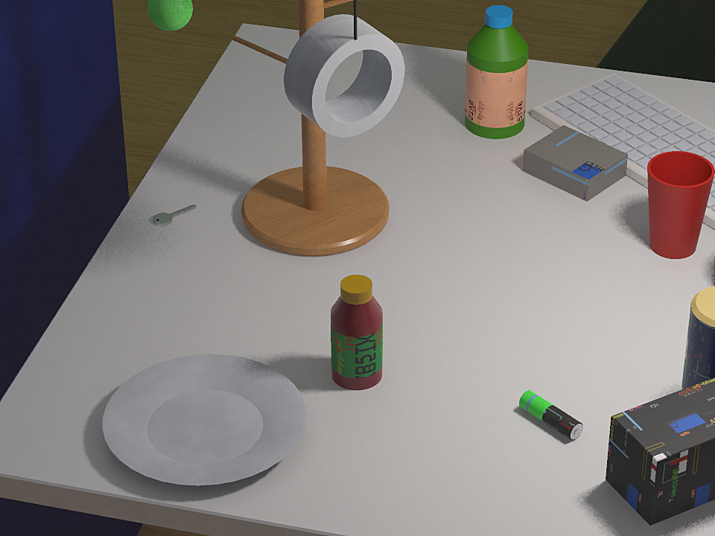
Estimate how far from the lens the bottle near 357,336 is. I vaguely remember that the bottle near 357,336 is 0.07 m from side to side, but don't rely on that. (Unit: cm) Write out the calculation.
Physical span ≈ 4.8 cm
Edge pixels: (331, 332), (382, 332)
Span in pixels = 382 − 331 = 51 px
Focal length ≈ 2030 px
Distance = focal length × physical span / span in pixels = 2030 × 4.8 / 51 = 191.1 cm
